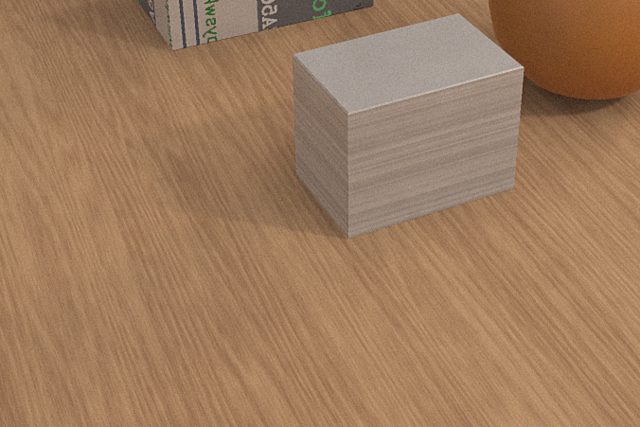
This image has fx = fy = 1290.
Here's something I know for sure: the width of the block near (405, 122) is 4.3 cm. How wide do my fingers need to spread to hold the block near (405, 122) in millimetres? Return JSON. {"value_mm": 43}
